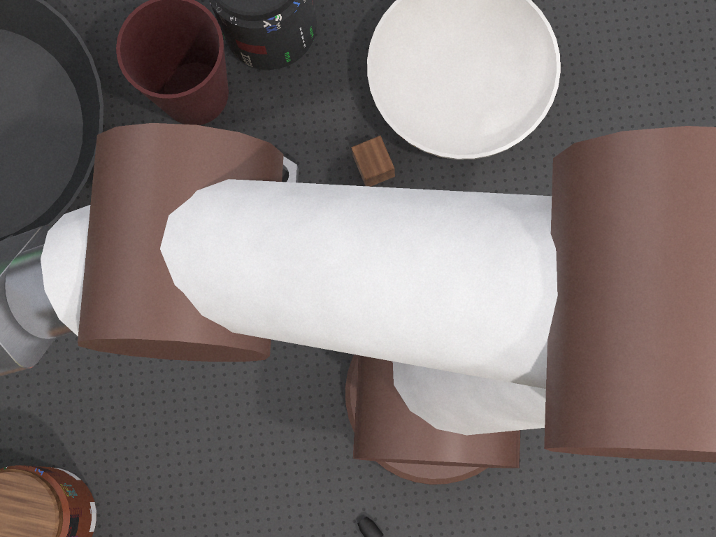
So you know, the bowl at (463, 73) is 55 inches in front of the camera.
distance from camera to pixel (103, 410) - 53.3 inches
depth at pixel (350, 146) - 54.9 inches
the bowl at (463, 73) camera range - 55 inches
